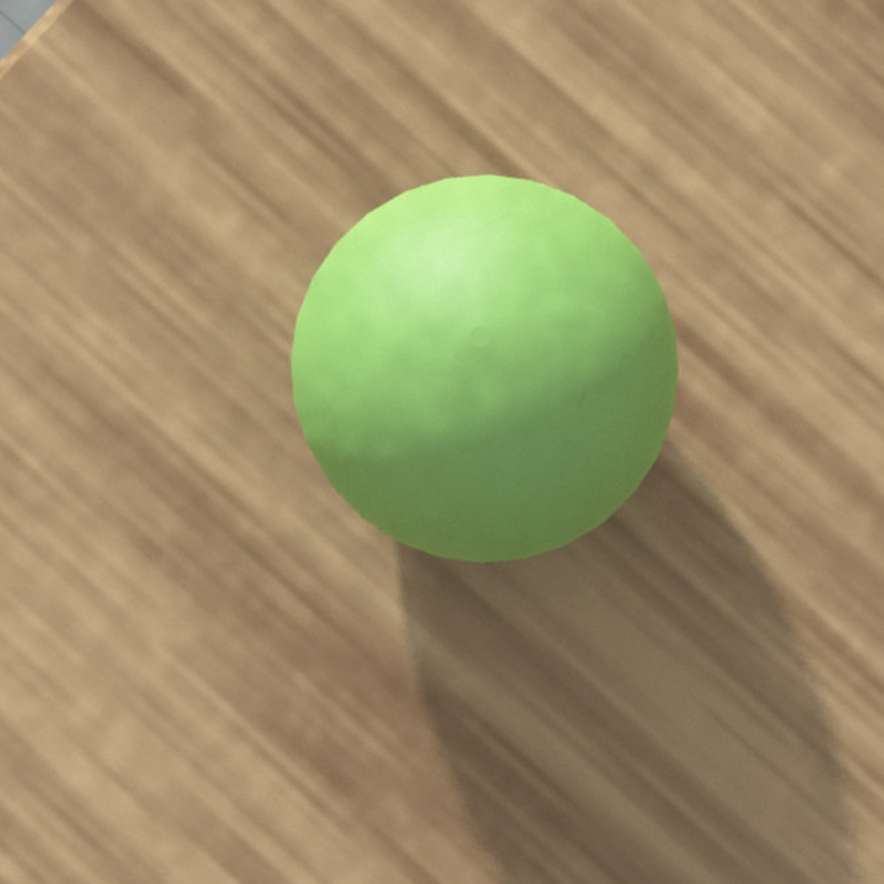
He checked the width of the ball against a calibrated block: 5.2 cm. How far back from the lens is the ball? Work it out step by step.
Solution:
Real span = 5.2 cm (given)
Endpoints: (302, 429), (667, 308)
Span in the image = sqrt((667 - 302)^2 + (429 - 308)^2) = 385 px
Focal length ≈ 3230 px
Depth = focal length * real span / span in the image = 3230 * 5.2 / 385 = 43.6 cm
